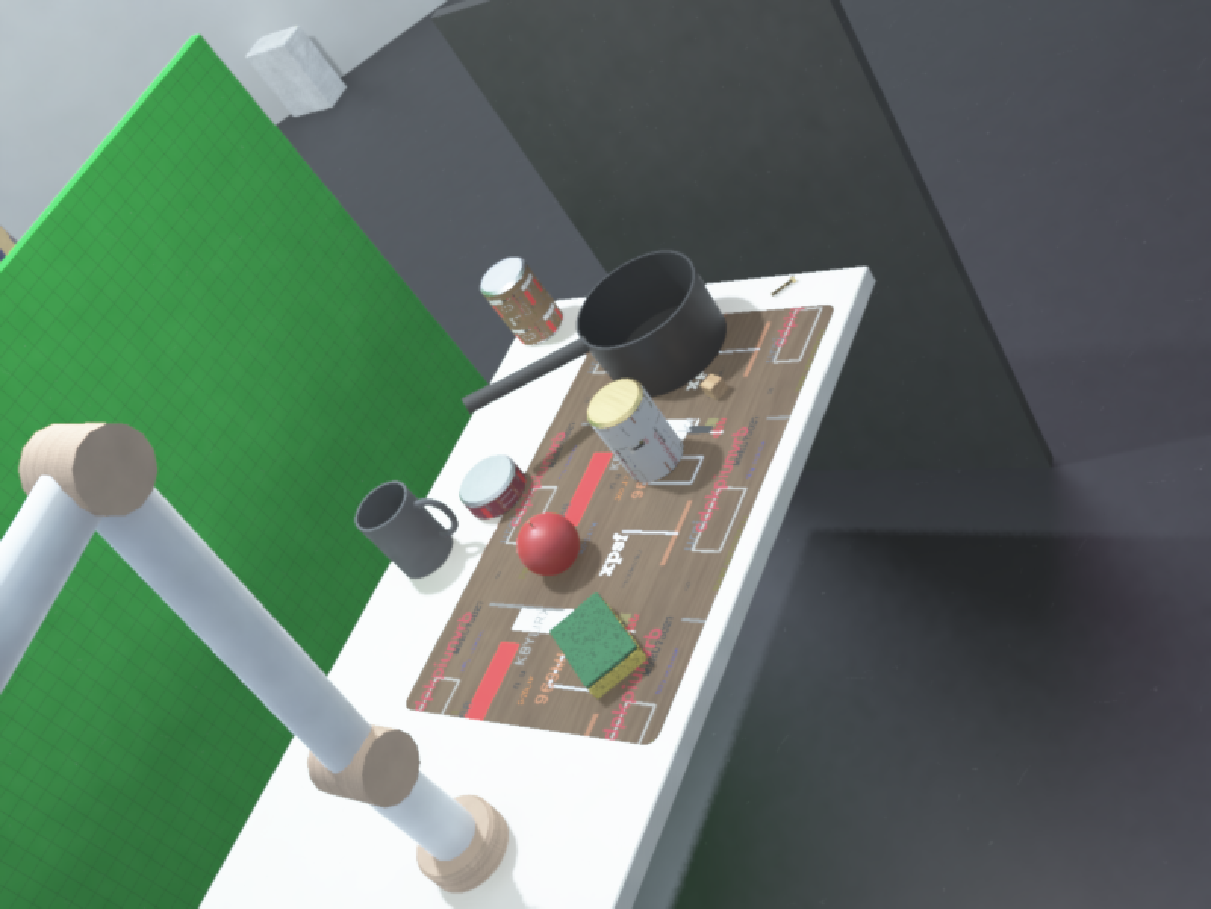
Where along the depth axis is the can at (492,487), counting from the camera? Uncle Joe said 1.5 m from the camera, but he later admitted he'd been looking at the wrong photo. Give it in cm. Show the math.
Actual size ≈ 8.0 cm
Edges: (470, 509), (515, 464)
Size in pixels = √((515 − 470)² + (509 − 464)²) = 64 px
Focal length ≈ 1370 px
Distance = focal length × actual size / size in pixels = 1370 × 8.0 / 64 = 171.2 cm
